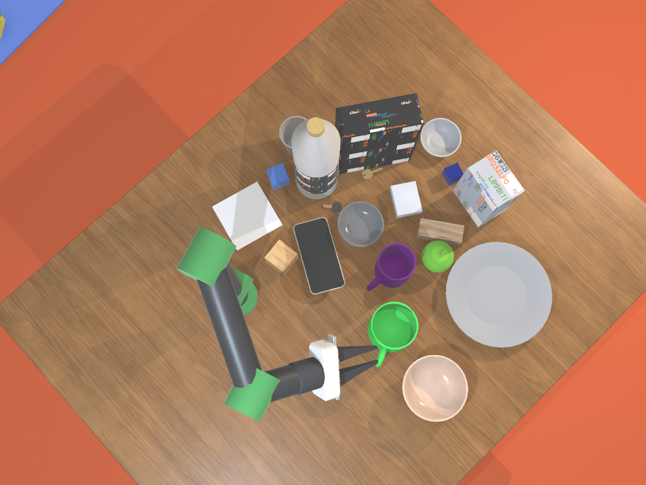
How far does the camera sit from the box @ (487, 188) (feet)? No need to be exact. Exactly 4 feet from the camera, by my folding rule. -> 4 feet
